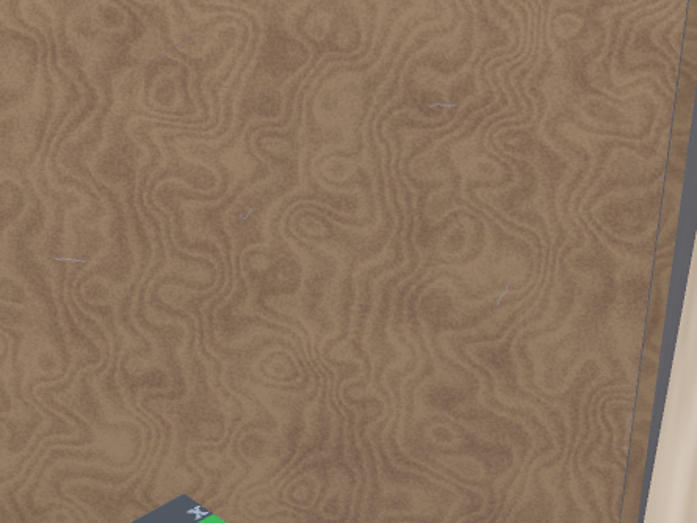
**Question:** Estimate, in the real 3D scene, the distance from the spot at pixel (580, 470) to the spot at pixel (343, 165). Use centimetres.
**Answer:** approx. 8 centimetres

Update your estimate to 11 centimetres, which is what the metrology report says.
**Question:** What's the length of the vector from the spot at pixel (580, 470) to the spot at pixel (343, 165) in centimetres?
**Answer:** 11 centimetres

